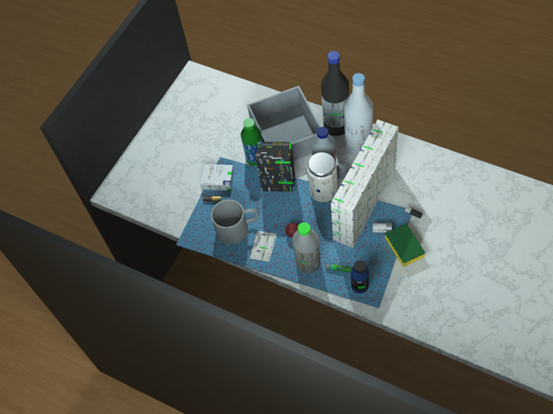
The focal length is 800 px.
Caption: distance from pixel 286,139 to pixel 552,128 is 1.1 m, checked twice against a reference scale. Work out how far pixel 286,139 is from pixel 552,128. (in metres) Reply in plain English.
The answer is 1.1 m.
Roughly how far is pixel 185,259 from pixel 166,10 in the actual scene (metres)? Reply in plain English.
0.85 m
